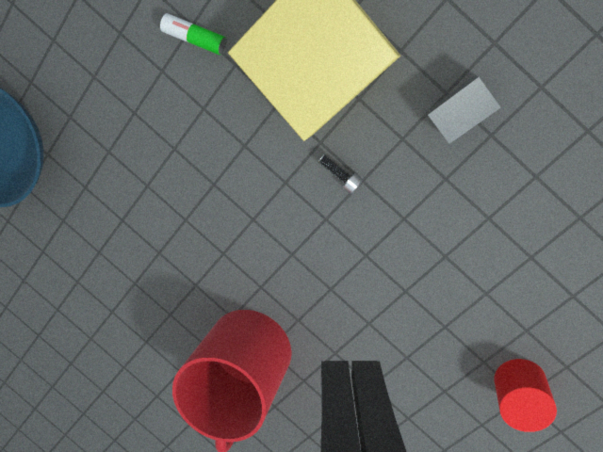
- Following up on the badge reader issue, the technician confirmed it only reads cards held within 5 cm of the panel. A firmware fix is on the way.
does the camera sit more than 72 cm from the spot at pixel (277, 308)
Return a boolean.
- false
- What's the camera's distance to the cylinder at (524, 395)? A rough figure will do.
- 39 cm
